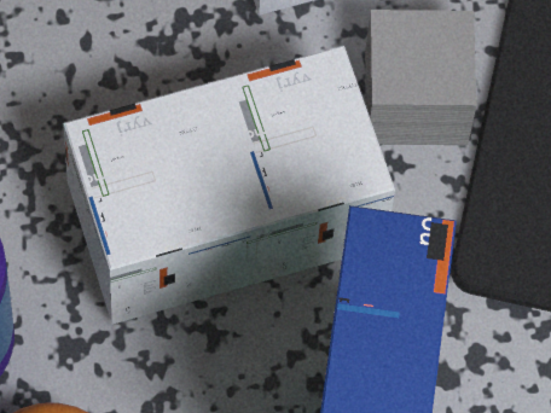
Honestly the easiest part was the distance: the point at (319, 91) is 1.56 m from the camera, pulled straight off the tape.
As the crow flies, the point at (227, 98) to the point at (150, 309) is 0.11 m.
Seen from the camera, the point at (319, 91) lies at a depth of 1.56 m.
